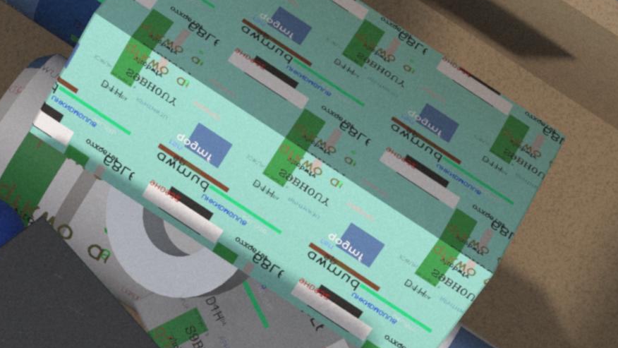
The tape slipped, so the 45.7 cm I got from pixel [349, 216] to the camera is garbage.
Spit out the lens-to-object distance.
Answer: It's roughly 107 cm from the lens.
